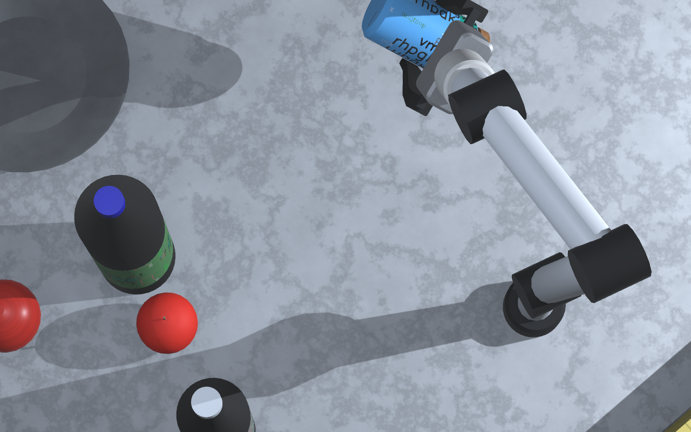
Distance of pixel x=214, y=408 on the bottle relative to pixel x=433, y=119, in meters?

Roughly 0.53 m.

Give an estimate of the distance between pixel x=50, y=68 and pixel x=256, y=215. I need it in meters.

Roughly 0.3 m.

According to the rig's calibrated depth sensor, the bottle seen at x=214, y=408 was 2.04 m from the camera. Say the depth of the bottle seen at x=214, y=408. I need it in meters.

2.04 m.

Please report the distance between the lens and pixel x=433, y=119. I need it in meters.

Roughly 2.41 m.

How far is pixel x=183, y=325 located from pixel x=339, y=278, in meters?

Roughly 0.19 m.

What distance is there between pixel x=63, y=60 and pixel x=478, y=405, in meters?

Roughly 0.63 m.

